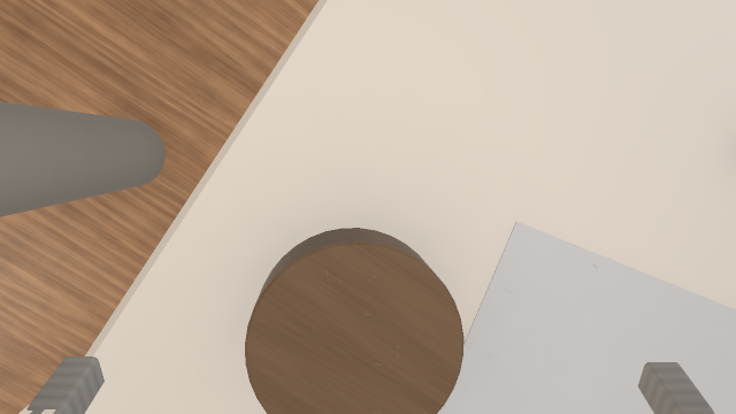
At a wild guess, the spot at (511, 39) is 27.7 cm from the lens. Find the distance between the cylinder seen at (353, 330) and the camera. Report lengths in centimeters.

In camera coordinates, the cylinder seen at (353, 330) has a depth of 11.4 centimetres.

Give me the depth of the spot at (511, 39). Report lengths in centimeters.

The depth of the spot at (511, 39) is 13 centimetres.

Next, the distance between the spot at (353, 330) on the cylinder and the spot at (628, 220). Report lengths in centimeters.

The segment joining the spot at (353, 330) on the cylinder and the spot at (628, 220) has a length of 7.9 centimetres.

